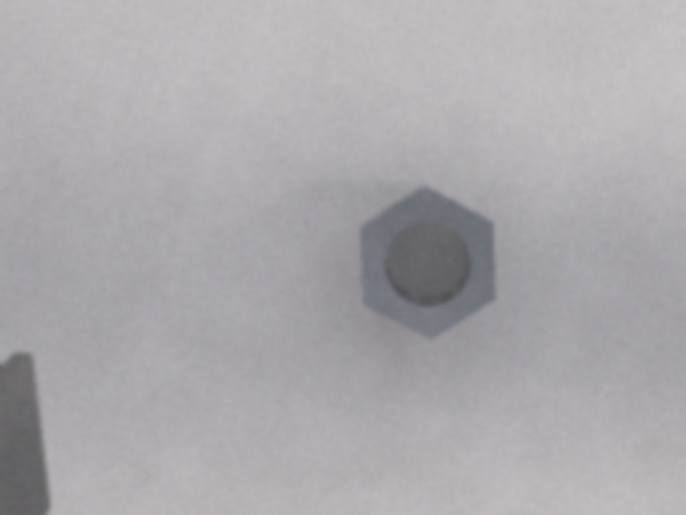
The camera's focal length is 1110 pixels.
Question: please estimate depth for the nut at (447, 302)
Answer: It's 32.2 cm away.

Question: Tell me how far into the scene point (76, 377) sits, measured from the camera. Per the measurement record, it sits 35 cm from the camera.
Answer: You said it's 35 cm.

